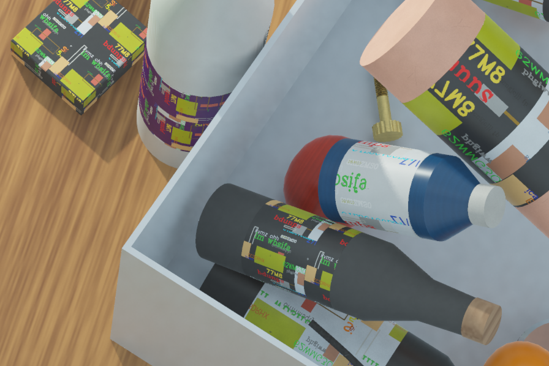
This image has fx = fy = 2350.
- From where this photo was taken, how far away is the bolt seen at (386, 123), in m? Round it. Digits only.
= 1.9
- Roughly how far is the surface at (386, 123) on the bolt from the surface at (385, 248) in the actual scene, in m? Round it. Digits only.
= 0.2
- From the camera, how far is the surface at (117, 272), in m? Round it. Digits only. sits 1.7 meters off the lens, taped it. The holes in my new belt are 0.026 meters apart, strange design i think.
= 1.7
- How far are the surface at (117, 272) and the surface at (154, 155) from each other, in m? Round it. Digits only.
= 0.1
